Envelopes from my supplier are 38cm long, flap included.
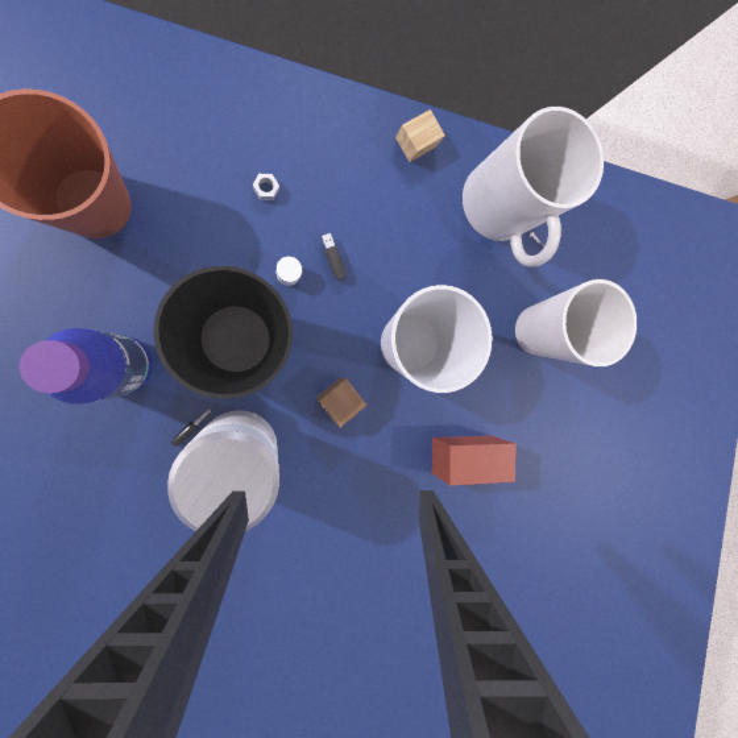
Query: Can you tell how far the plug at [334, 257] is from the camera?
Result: 38.3cm
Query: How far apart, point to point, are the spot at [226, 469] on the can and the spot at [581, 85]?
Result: 95.2cm
